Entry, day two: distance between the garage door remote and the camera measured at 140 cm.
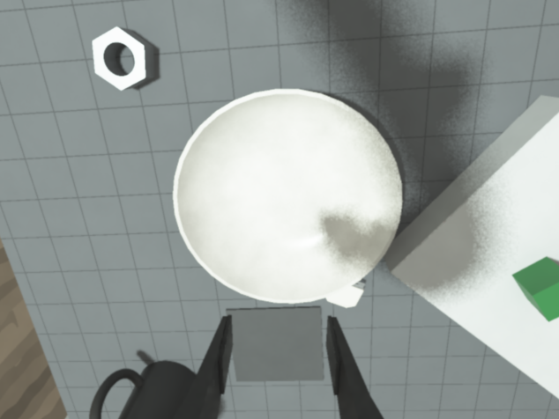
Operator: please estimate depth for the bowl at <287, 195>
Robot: Roughly 33.2 cm from the viewpoint.
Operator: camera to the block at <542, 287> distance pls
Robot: 28.4 cm.
